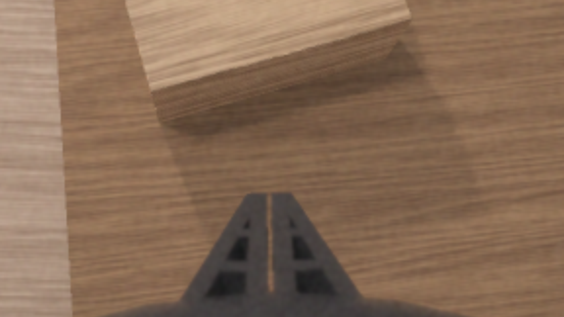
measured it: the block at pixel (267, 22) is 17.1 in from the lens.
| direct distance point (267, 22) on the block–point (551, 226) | 8.3 in |
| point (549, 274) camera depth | 19.6 in |
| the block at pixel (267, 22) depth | 17.1 in |
